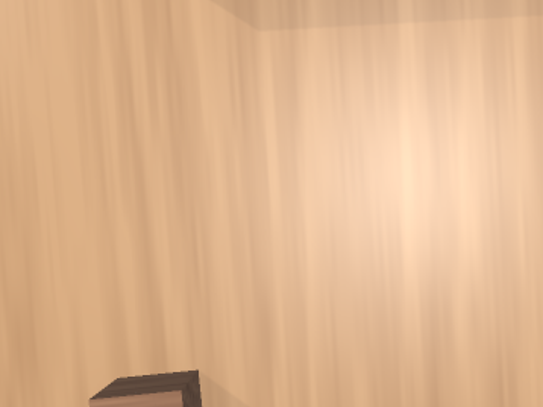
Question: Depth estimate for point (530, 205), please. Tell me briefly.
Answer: About 19.3 centimeters from the camera.

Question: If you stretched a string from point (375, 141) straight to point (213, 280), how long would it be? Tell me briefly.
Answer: approx 6.6 centimeters

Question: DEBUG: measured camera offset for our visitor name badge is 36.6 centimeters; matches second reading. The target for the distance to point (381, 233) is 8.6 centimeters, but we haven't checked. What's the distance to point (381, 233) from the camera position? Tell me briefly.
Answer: 19.6 centimeters, roughly.

